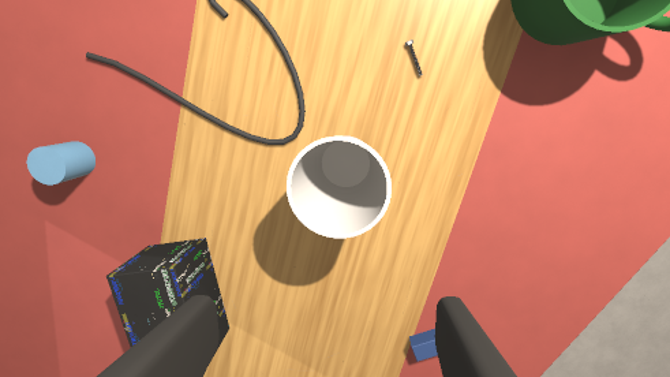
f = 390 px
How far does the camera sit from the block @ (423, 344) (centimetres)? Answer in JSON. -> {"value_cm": 37}
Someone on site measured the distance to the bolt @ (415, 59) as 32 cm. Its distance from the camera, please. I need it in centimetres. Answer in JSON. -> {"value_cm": 32}
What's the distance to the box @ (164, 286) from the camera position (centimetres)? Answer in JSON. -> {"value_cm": 32}
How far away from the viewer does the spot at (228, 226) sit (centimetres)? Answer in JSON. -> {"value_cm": 37.4}
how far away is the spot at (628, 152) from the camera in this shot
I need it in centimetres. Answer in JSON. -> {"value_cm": 32.8}
